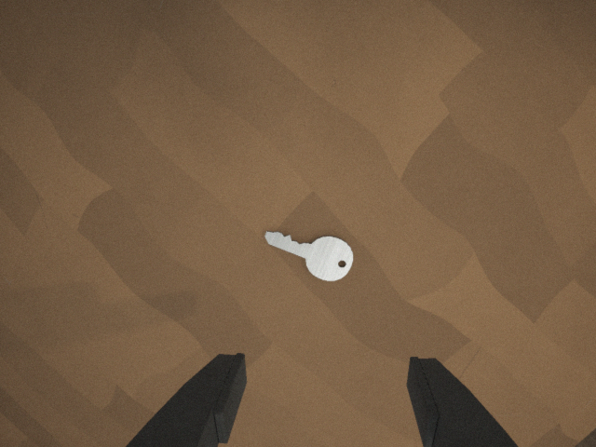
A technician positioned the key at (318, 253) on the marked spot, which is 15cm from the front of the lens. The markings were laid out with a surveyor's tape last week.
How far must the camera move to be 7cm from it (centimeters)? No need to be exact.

8cm

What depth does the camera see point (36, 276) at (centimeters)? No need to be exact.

17cm

